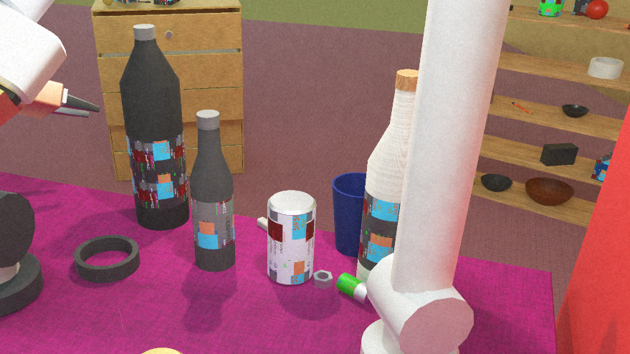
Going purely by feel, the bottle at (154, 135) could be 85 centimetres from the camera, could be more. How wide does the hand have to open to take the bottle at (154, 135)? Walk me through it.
Depth ≈ 90.2 cm
Edges: (125, 130), (182, 123)
Apparent size = sqrt((182 - 125)^2 + (130 - 123)^2) = 57 px
Focal length ≈ 600 px
Physical size = depth * apparent size / focal length = 90.2 * 57 / 600 = 8.6 cm
